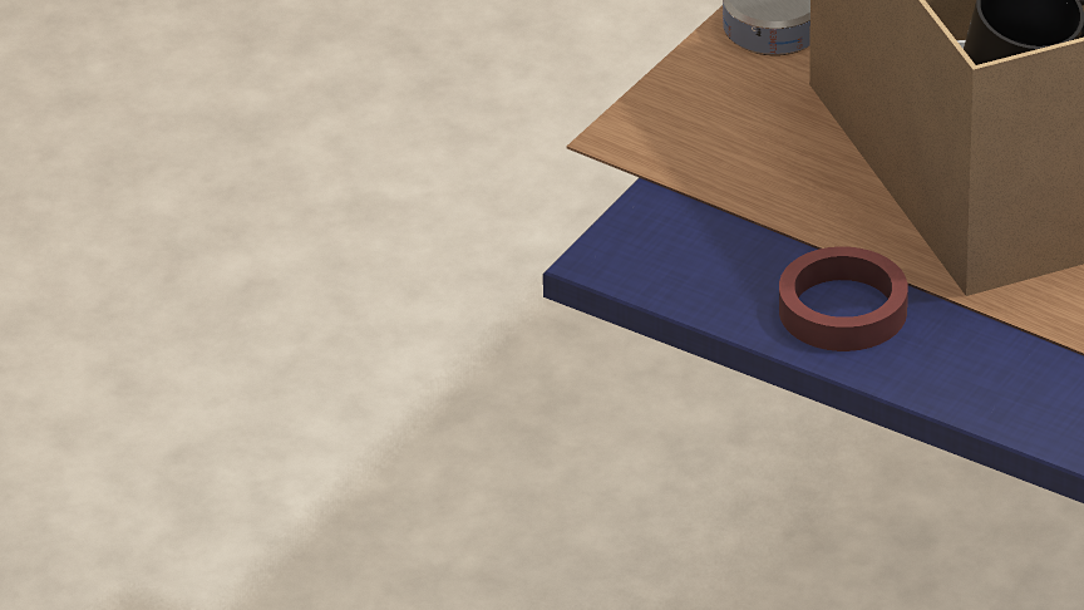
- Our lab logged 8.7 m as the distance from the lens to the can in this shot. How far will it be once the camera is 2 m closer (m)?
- 6.7 m
